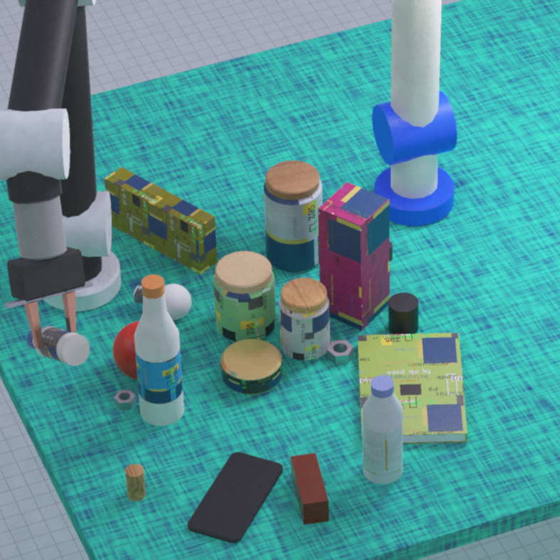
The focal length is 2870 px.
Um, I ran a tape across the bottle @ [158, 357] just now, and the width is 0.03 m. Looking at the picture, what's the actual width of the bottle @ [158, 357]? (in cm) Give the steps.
Physical size = 3.0 cm (as stated)
Answer: 3.0 cm
